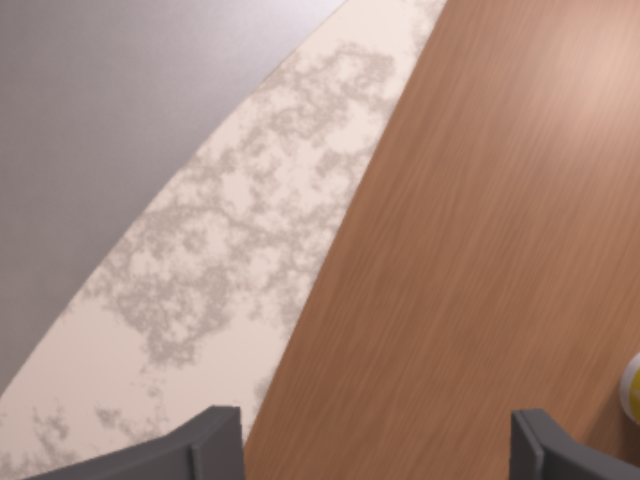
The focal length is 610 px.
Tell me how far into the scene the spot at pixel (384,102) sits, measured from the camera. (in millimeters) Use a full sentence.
The z-distance from the camera to the spot at pixel (384,102) is 333 mm.
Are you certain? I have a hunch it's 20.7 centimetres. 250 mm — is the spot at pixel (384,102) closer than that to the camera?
Nope
